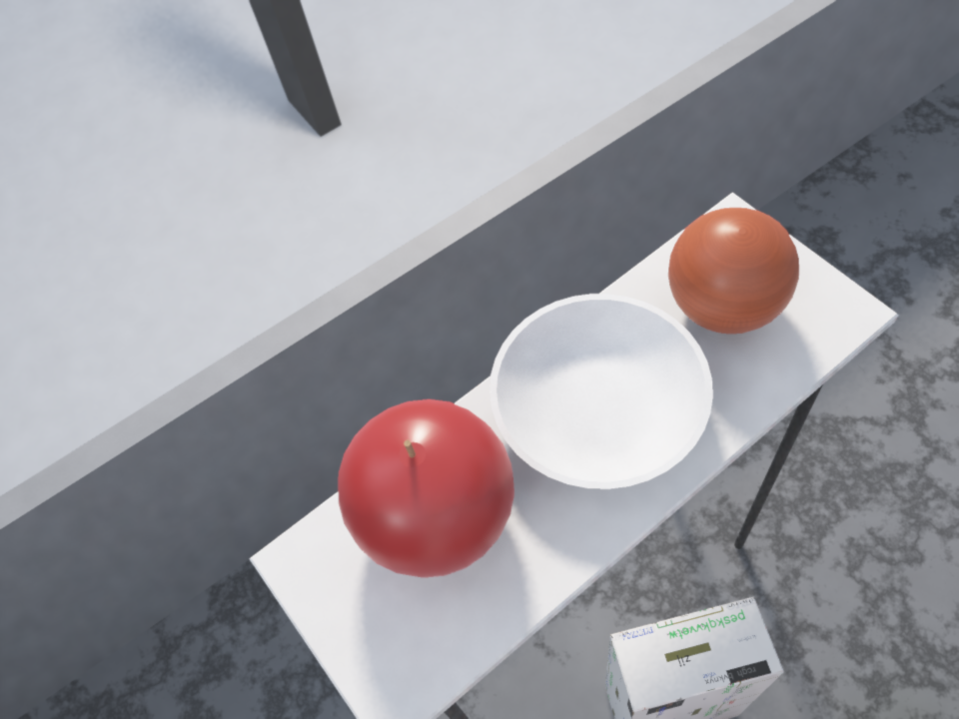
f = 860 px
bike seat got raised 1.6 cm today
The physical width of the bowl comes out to 9 cm.
